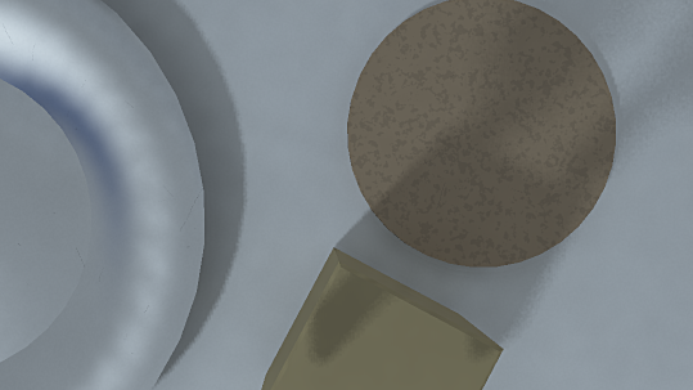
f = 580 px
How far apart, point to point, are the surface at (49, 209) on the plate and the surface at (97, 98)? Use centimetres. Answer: 4
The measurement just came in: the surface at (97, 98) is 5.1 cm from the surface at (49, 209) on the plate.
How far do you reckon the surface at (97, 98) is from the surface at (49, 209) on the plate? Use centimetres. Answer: 5.1
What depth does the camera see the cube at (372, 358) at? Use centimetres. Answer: 18.8
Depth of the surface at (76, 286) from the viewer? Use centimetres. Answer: 23.9
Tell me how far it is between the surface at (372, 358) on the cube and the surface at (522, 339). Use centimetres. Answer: 9.6
